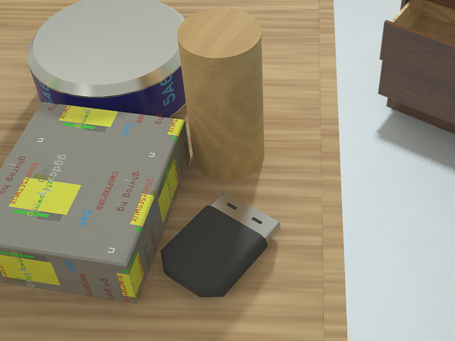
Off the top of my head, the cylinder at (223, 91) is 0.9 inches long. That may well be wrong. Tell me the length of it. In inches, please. around 3.3 inches
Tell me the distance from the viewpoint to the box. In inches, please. around 11.6 inches
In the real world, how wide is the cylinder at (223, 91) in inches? around 1.4 inches
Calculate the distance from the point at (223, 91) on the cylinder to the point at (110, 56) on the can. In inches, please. around 3.3 inches
